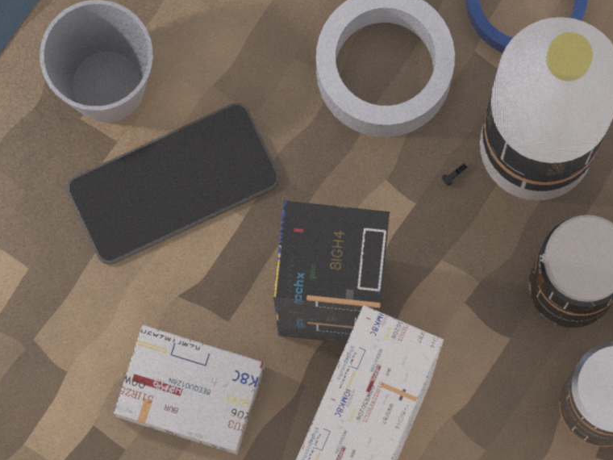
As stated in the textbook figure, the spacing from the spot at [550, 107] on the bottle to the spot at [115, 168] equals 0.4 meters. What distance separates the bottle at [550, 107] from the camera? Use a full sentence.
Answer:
The distance from the camera to the bottle at [550, 107] is 1.97 meters.
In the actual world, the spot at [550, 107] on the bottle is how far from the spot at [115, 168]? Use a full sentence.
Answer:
The Euclidean distance from the spot at [550, 107] on the bottle to the spot at [115, 168] measures 0.4 meters.
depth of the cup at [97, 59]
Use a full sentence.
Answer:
The camera is separated from the cup at [97, 59] by 2.24 meters.
